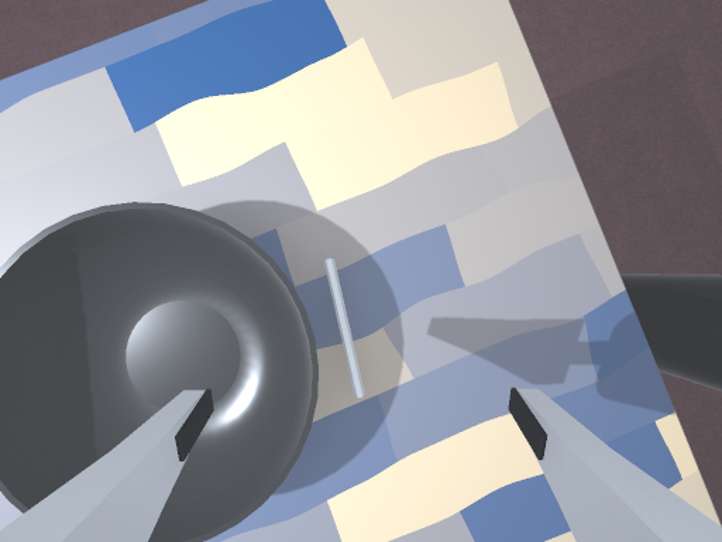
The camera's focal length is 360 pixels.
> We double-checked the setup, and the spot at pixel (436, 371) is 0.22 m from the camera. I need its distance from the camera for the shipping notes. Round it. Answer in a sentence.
The camera is 0.22 m from the spot at pixel (436, 371).
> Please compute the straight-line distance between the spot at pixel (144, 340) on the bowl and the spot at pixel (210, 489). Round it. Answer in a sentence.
I get 0.09 m.
